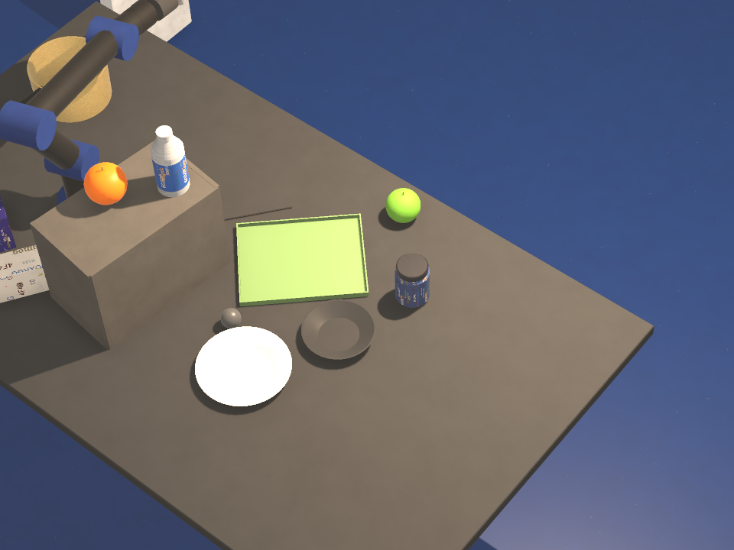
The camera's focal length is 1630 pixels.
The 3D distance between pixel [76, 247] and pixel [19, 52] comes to 2 metres.
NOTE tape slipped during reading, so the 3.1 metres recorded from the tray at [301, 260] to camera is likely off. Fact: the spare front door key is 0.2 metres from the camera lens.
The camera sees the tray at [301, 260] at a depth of 3.2 metres.
